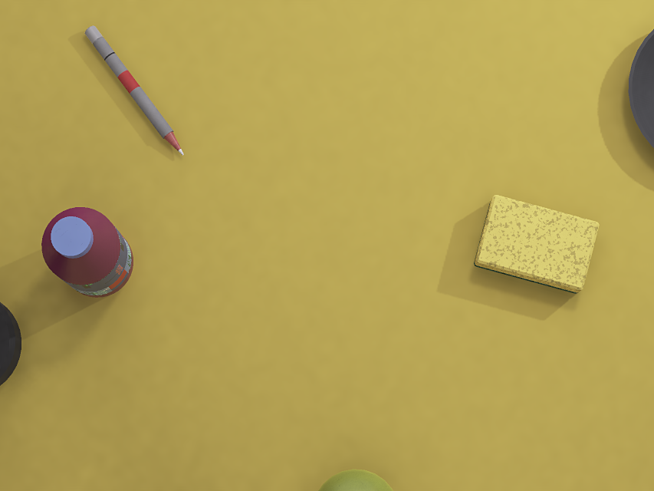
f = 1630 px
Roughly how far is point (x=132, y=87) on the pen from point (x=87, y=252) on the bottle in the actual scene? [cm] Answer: 20
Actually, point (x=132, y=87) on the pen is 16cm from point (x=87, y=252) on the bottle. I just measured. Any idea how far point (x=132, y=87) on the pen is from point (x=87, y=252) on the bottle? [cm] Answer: 16
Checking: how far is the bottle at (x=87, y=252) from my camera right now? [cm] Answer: 100
